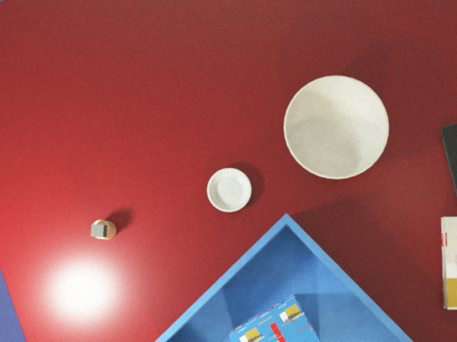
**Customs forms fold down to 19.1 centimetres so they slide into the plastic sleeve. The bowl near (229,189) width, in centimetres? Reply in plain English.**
About 7.5 centimetres.

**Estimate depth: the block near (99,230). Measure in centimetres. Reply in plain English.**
Estimated at 103.3 centimetres.

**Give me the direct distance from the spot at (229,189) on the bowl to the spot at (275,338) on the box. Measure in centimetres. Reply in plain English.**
Looks like 27.3 centimetres.

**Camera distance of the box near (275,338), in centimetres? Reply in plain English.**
Roughly 98.2 centimetres from the viewpoint.

